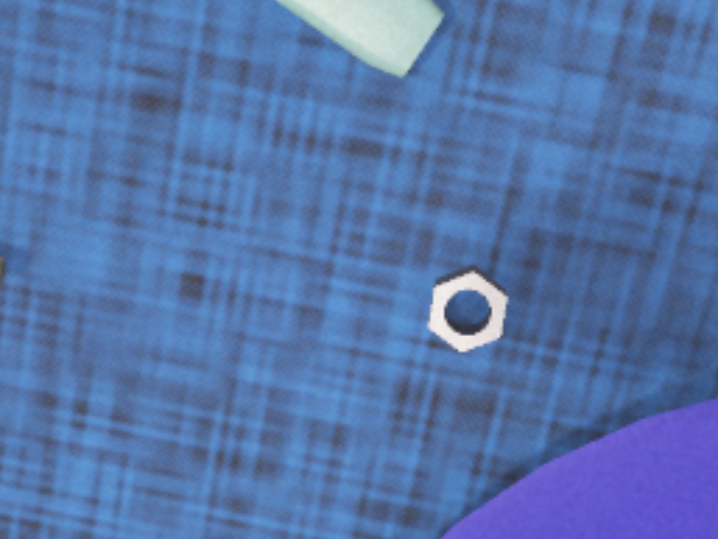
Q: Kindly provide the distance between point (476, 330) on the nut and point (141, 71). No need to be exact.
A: Approximately 3 inches.
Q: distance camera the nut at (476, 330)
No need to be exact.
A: Approximately 9 inches.
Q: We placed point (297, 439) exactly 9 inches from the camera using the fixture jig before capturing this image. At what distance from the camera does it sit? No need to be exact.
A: 9 inches.
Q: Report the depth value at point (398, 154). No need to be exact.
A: Approximately 9 inches.
